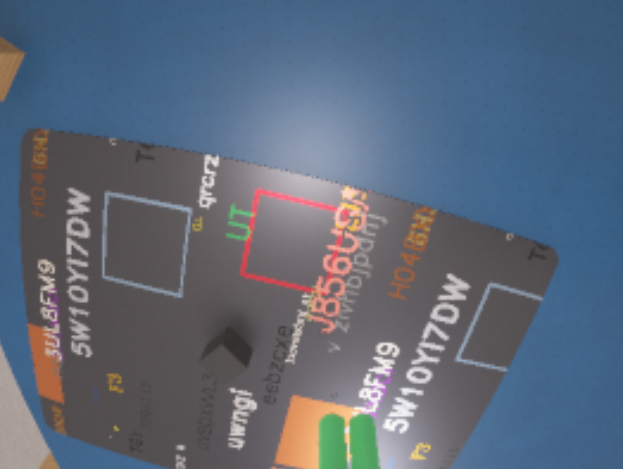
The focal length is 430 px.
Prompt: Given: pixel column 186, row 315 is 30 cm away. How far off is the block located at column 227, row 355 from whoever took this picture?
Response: 27.9 cm

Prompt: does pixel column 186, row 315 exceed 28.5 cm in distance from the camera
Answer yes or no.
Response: Yes

